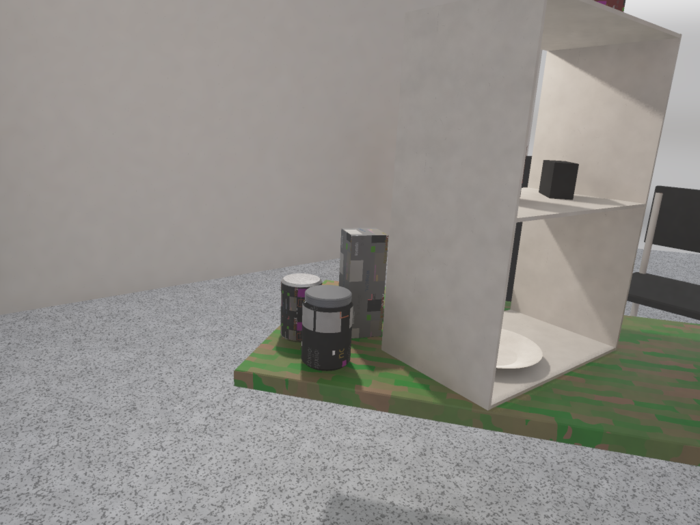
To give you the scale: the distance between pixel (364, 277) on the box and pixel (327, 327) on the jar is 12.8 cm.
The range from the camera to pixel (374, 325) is 74.1 cm.
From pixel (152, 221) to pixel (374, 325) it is 193.9 cm.
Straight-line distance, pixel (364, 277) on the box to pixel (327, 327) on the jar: 12.8 cm.
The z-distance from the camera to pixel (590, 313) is 76.6 cm.
